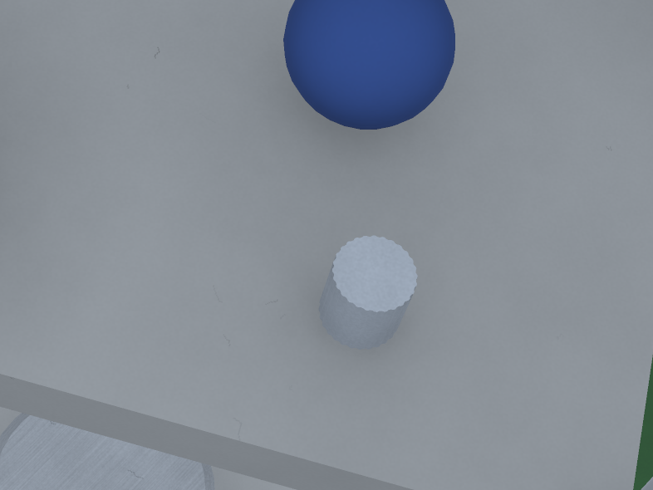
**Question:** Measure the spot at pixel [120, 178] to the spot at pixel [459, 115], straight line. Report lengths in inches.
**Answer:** 3.3

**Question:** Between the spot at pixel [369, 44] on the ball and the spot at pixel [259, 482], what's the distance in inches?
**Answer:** 12.7

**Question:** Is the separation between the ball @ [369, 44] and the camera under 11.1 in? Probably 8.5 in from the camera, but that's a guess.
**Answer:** No.

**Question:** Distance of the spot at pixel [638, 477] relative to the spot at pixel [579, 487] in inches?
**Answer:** 13.8

